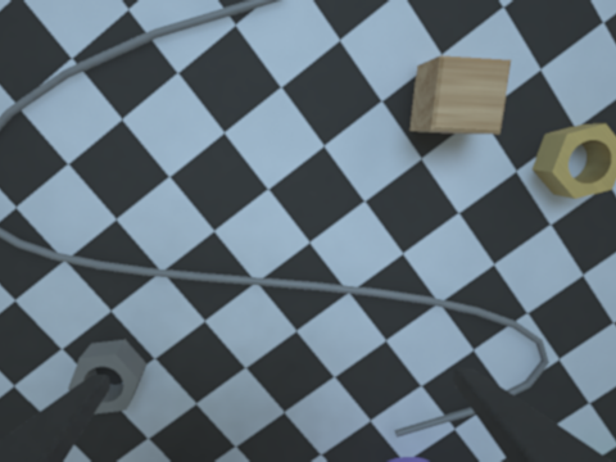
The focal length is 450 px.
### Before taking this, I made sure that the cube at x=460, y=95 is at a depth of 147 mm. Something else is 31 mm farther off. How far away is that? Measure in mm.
178 mm

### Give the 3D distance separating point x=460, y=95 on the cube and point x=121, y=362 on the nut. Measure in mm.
about 152 mm

